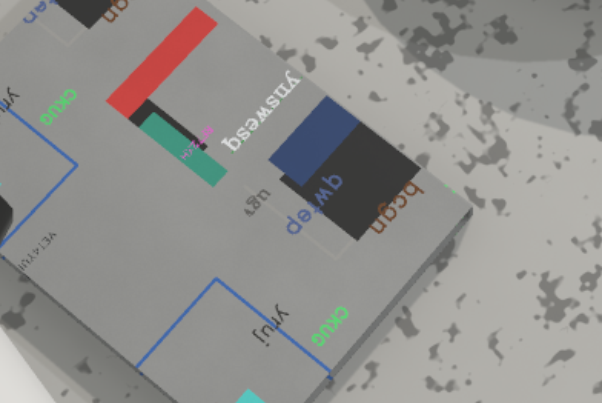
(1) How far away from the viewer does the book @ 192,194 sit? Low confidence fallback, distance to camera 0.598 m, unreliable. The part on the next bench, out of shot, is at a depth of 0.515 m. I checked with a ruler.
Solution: about 0.67 m
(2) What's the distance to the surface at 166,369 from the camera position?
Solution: about 0.649 m
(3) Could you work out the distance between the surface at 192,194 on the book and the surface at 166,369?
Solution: about 0.064 m
